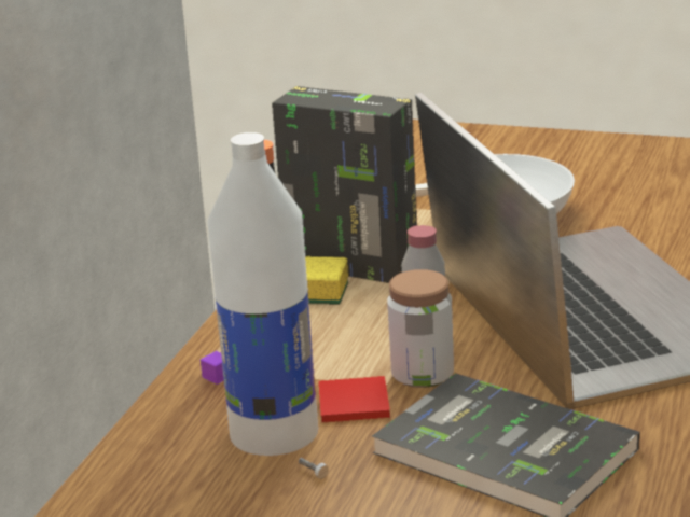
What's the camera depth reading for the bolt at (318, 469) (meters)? 1.49 meters or so.
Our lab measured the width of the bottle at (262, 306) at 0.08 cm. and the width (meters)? That 0.08 cm doesn't fit this picture. I'd estimate 0.08 meters.
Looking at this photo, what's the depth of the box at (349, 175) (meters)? 1.82 meters or so.
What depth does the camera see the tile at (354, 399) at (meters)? That's 1.61 meters.
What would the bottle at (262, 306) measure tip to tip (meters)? My estimate is 0.32 meters.
